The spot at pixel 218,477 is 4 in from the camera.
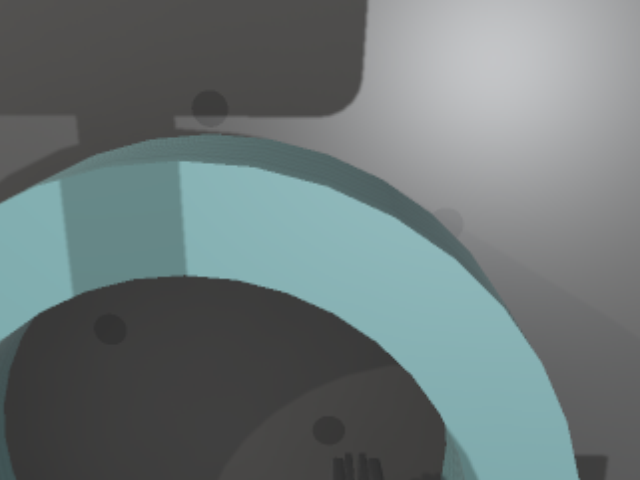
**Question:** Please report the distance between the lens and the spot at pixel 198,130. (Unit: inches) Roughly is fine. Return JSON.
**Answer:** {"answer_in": 3}

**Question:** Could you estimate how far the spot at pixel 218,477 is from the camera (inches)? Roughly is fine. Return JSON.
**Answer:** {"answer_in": 4}

